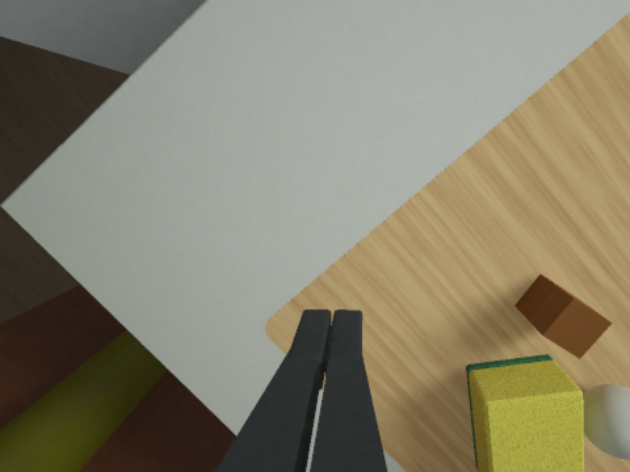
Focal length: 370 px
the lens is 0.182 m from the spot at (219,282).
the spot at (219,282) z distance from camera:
0.182 m
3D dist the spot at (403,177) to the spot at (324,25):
0.069 m
